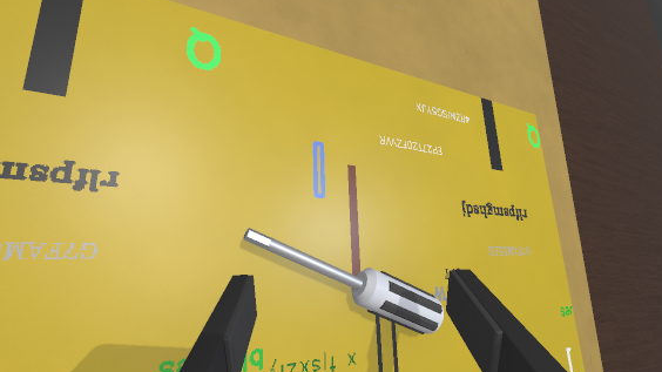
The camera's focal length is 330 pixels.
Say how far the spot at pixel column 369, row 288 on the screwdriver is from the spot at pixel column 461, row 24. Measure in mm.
220 millimetres
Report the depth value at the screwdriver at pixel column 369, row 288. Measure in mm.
143 millimetres
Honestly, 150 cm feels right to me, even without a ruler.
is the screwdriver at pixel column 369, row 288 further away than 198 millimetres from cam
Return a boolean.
false
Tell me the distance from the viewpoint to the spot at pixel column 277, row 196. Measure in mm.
149 millimetres
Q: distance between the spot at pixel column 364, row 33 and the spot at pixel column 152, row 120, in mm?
135 millimetres
